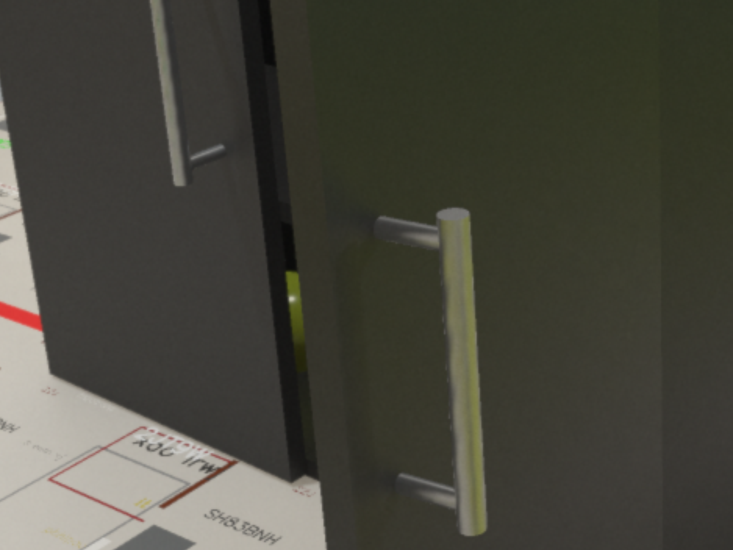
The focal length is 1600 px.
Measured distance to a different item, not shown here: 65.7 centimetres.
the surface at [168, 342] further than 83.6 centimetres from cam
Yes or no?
Yes

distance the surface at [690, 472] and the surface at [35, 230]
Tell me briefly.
That's roughly 50.5 centimetres.

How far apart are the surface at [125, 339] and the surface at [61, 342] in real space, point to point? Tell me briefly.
It's about 8.1 centimetres.

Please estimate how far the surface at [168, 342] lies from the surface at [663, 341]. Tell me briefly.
They're about 38.1 centimetres apart.

